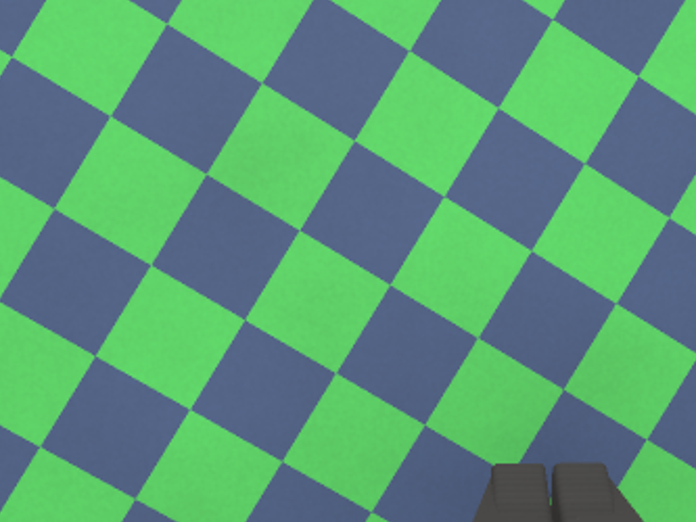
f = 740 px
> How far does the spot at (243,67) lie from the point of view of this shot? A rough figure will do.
It's 0.11 metres away.
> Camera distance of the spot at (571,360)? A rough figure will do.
0.11 metres or so.
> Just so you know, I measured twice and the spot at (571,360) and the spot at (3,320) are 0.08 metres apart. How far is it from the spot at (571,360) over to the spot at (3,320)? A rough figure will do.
It's 0.08 metres, as stated.
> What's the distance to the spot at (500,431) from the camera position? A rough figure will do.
The camera is 0.11 metres from the spot at (500,431).
